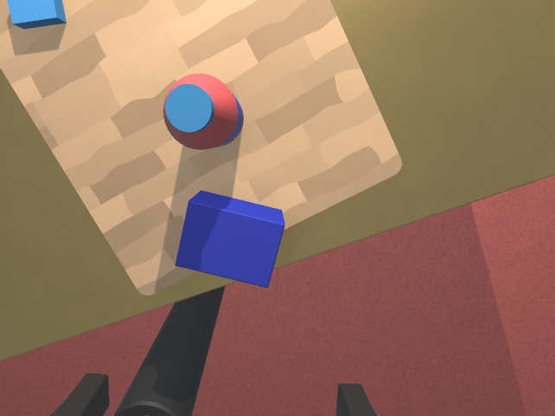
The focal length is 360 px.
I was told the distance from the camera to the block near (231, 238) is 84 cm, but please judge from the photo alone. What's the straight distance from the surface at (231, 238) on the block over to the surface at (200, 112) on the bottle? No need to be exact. My estimate is 13 cm.
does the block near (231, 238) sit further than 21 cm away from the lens yep
